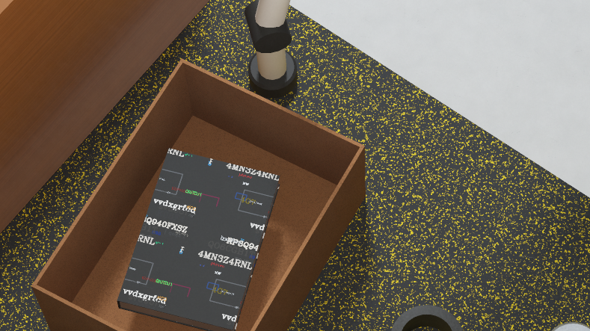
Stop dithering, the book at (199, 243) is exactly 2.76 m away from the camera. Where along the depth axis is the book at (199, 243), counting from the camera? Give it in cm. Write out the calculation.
Distance = 276.0 cm (given)
Answer: 276.0 cm
